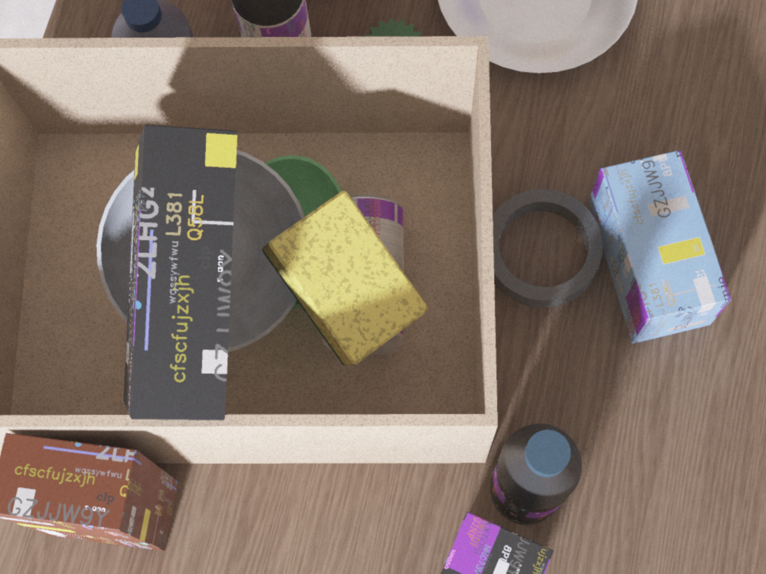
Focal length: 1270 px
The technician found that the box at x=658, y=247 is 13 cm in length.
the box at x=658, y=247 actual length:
13 cm
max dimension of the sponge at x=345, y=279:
9.9 cm
